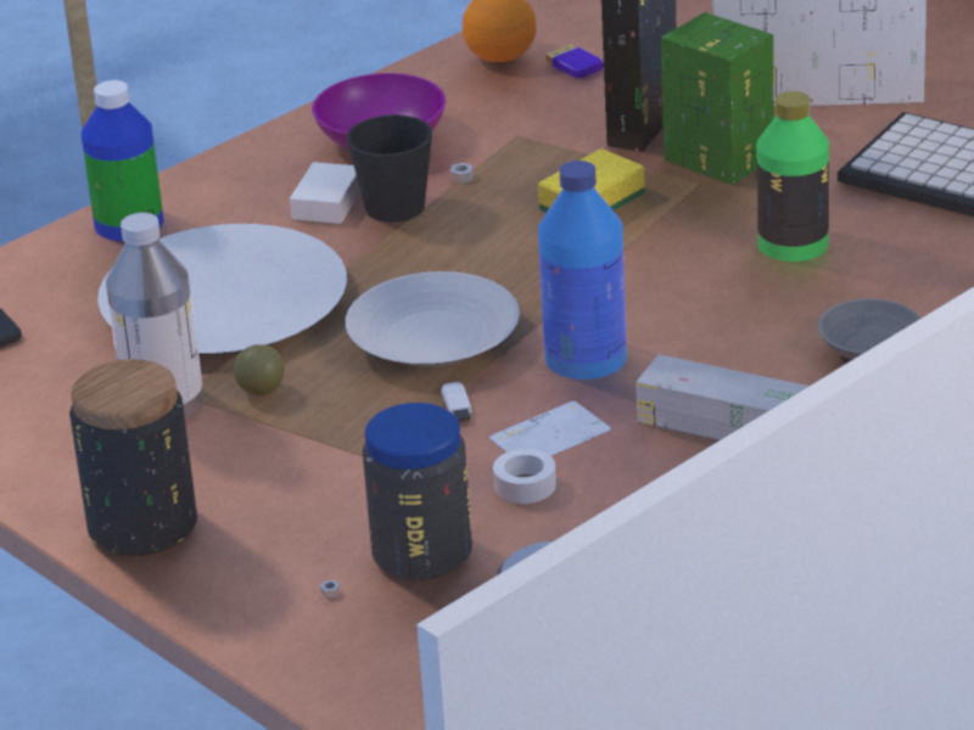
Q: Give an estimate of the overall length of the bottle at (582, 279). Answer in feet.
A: 0.6
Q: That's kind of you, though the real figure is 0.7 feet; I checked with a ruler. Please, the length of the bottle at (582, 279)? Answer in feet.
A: 0.7
